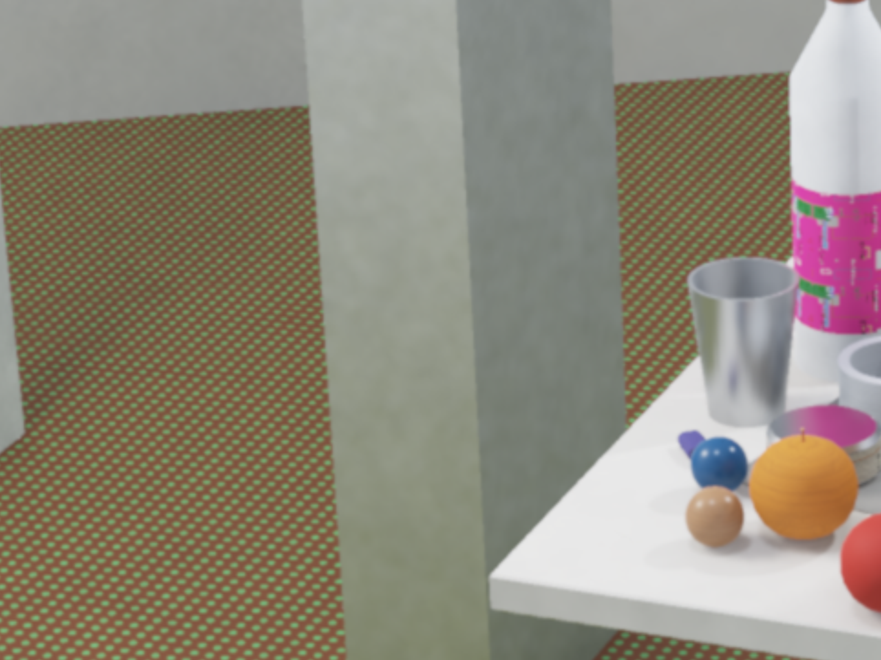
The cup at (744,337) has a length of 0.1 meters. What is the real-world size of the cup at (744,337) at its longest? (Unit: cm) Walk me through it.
Real span ≈ 10.0 cm (given)
So the length is 10.0 cm.
